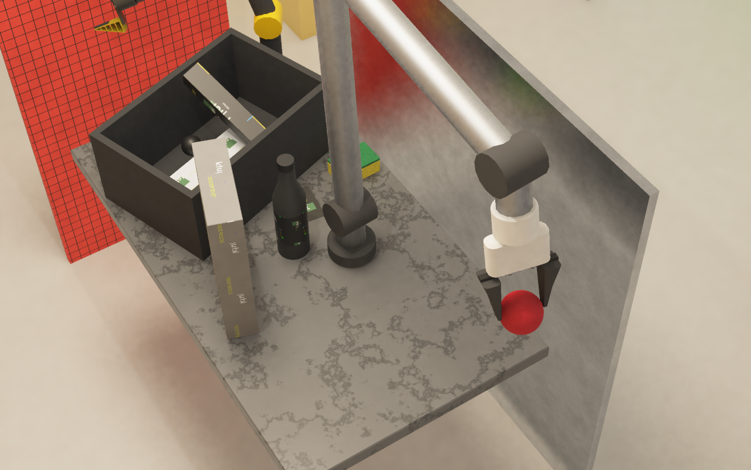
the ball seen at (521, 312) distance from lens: 5.8 feet
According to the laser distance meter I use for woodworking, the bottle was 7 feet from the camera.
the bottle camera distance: 7 feet
